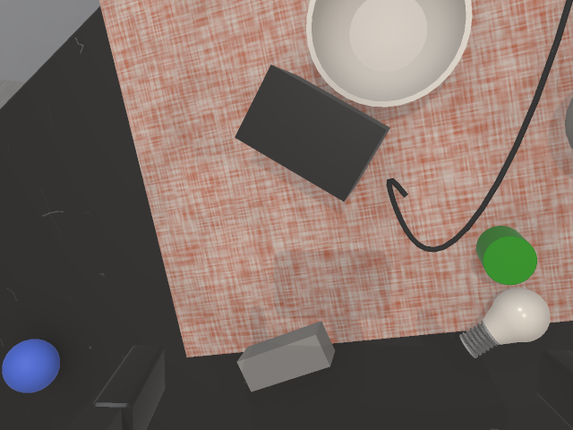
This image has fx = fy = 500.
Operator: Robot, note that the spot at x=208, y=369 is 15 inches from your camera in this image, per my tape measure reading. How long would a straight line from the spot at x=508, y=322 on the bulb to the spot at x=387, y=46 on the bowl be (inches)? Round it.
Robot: ~7 inches
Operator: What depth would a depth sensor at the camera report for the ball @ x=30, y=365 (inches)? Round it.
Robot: ~15 inches
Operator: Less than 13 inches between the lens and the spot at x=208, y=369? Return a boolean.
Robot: False
